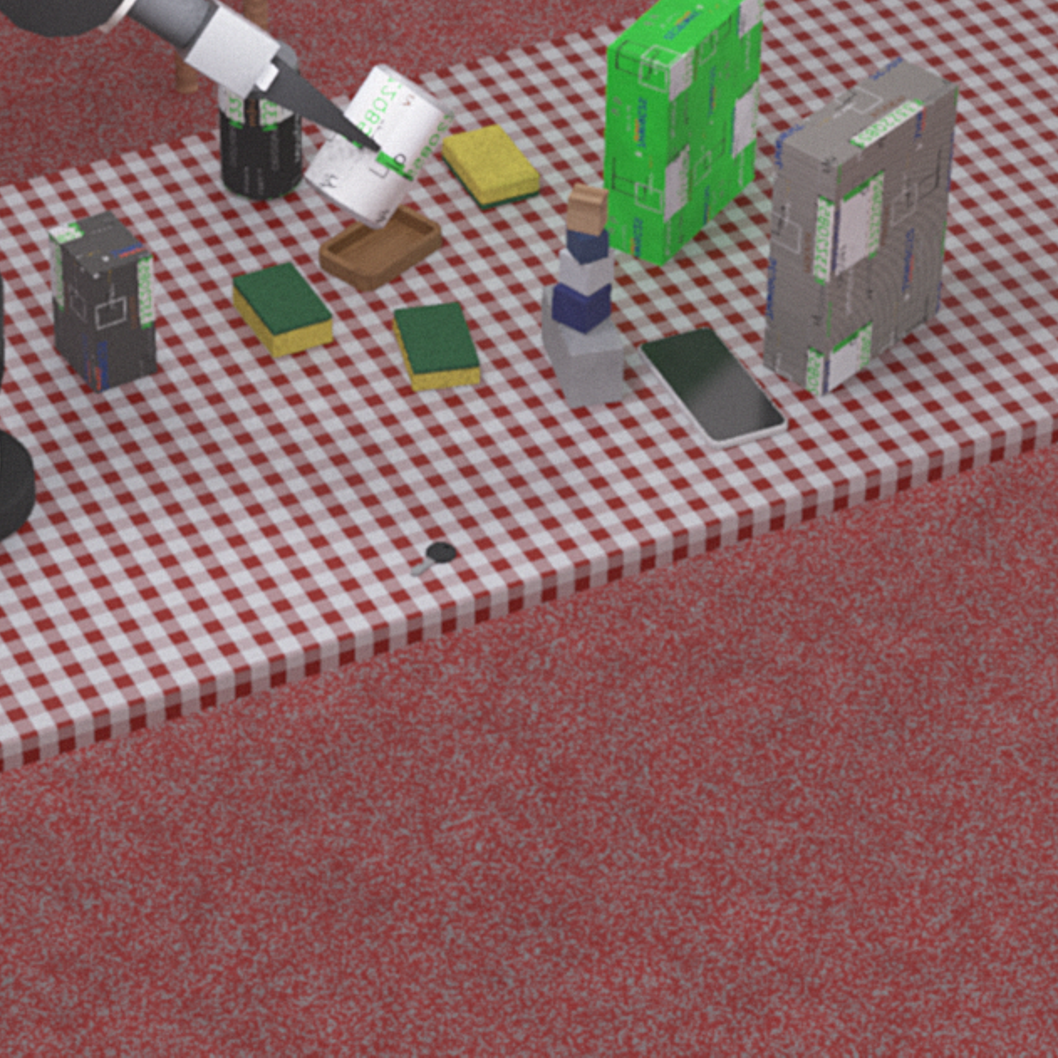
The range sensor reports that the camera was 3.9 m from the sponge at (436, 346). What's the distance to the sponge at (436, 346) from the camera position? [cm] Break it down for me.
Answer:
Distance = 390.0 cm (as stated)
Answer: 390.0 cm
